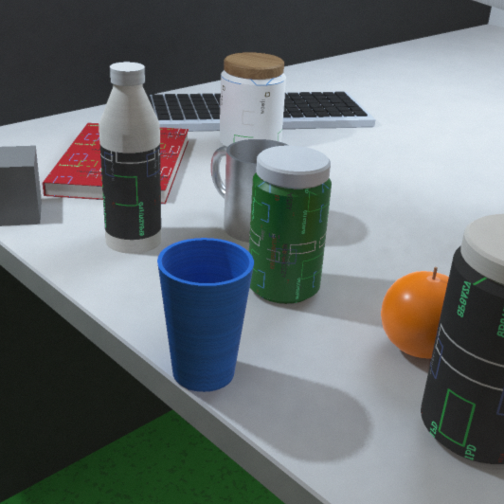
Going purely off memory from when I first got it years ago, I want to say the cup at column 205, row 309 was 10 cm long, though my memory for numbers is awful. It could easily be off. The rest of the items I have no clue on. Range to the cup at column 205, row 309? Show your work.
Physical size ≈ 10.9 cm
Endpoints: (202, 238), (222, 386)
Apparent size = sqrt((222 - 202)^2 + (386 - 238)^2) = 149 px
Focal length ≈ 730 px
Distance from the camera = focal length * physical size / apparent size = 730 * 10.9 / 149 = 53.4 cm
